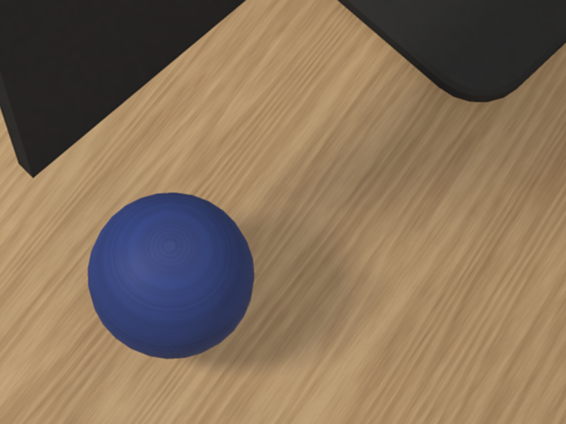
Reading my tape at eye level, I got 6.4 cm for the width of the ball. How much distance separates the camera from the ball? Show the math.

Actual size = 6.4 cm (your figure)
Opposite edges: (97, 315), (242, 236)
Apparent size = √((242 − 97)² + (315 − 236)²) = 165 px
Focal length ≈ 1120 px
Depth = focal length × actual size / apparent size = 1120 × 6.4 / 165 = 43.4 cm
